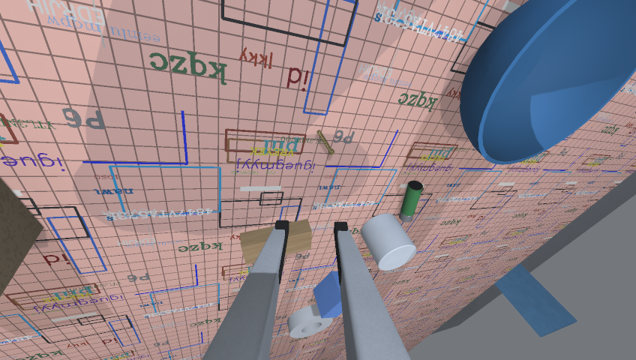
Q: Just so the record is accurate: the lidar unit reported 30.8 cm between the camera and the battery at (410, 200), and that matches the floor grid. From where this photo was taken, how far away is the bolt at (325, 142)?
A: About 22.4 cm.
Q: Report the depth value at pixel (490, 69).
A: About 17.1 cm.
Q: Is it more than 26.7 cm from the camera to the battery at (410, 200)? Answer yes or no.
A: Yes.
